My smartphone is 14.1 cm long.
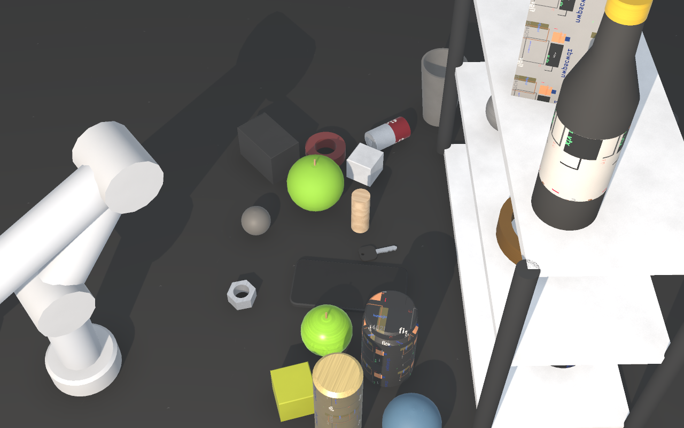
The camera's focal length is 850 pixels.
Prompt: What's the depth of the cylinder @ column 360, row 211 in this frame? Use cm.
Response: The camera sees the cylinder @ column 360, row 211 at a depth of 112.3 cm.

